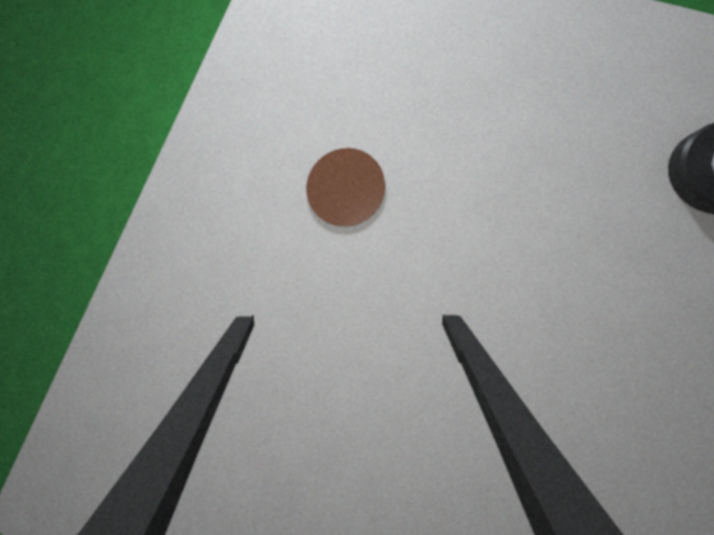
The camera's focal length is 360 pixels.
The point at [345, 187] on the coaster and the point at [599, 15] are 33.2 cm apart.
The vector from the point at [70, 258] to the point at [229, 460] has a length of 134 cm.
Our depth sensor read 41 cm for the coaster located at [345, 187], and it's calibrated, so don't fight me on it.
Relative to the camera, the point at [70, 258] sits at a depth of 133.5 cm.
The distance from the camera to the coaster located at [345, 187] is 41 cm.
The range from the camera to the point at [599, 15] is 38.7 cm.
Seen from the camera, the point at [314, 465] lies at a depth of 40 cm.
